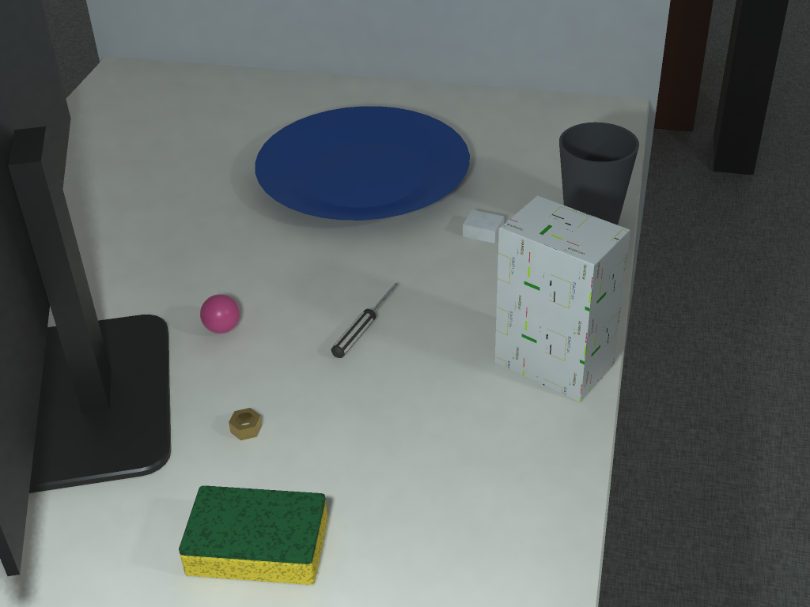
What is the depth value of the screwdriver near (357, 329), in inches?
43.3

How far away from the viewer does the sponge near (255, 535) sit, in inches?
34.6

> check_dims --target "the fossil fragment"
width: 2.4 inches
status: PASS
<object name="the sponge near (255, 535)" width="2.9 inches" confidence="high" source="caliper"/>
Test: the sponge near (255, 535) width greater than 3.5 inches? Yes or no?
No.

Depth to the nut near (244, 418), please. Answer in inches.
39.9

